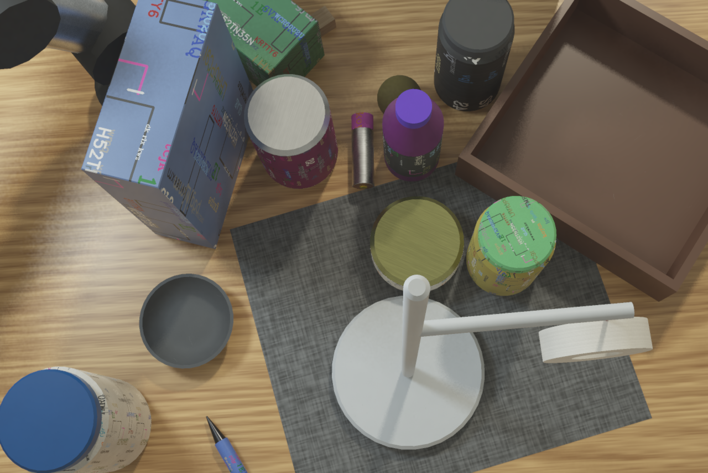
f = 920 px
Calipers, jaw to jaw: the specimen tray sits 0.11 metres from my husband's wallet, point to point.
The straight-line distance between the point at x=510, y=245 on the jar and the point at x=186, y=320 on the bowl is 0.312 metres.
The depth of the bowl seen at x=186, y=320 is 0.853 metres.
